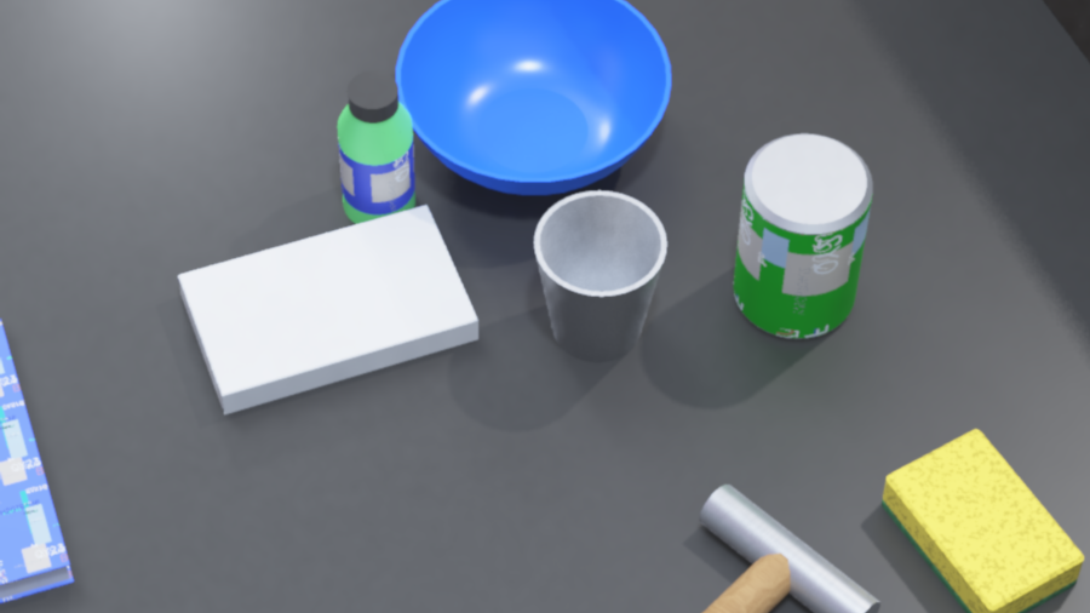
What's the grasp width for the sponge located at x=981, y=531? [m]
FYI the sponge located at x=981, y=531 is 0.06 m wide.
0.06 m.

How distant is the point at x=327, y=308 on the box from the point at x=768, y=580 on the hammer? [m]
0.27 m.

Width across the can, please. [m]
0.06 m.

